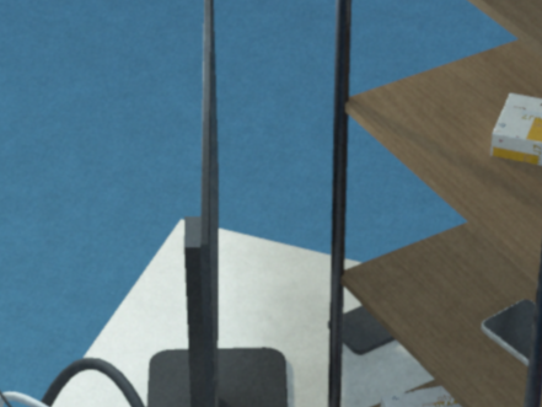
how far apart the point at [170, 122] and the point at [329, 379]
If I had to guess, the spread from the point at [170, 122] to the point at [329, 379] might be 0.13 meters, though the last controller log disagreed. 2.26 meters
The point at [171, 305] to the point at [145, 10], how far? 2.46 meters
